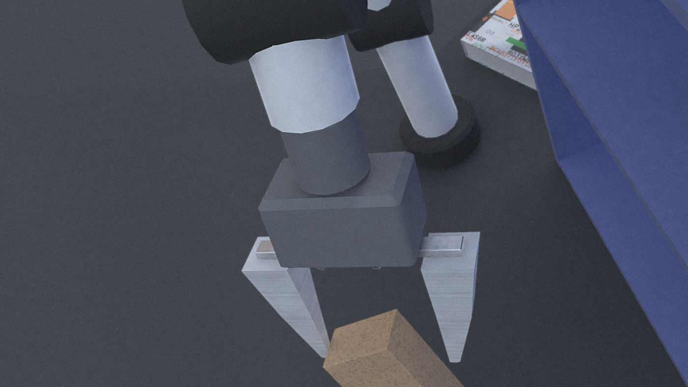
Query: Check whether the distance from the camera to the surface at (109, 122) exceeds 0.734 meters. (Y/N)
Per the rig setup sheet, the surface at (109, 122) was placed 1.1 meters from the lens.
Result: Y.
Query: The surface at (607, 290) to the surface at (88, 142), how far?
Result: Approx. 0.737 meters.
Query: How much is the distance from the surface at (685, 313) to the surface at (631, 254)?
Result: Approx. 0.07 meters.
